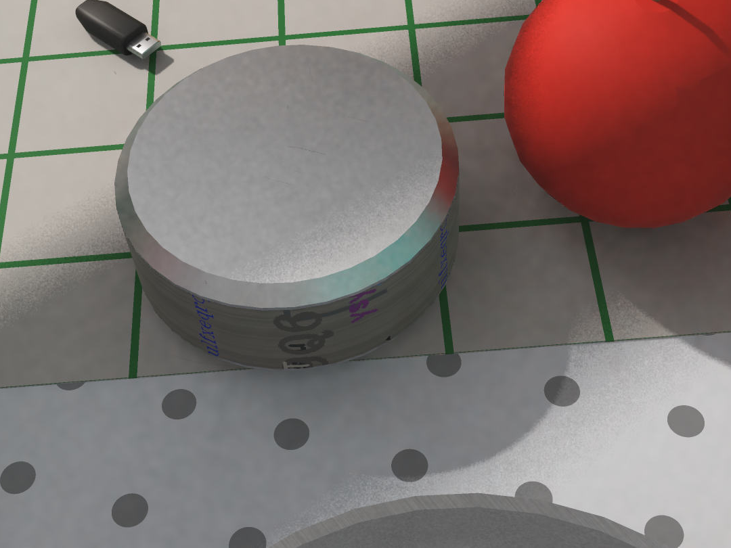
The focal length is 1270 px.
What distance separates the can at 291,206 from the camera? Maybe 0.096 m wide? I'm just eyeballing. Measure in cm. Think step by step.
Physical size ≈ 8.2 cm
Opposite edges: (133, 260), (457, 152)
Size in the image = √((457 − 133)² + (260 − 152)²) = 342 px
Distance from the camera = focal length × physical size / size in the image = 1270 × 8.2 / 342 = 30.5 cm
